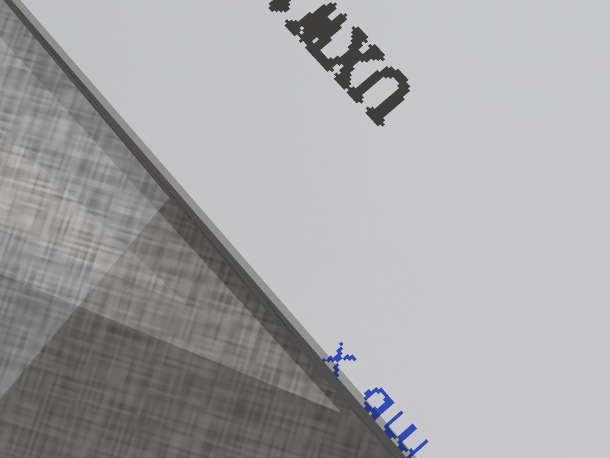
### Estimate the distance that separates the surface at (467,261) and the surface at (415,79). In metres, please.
0.022m

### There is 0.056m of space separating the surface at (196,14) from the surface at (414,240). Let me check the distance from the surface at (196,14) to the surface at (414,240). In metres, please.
0.056m

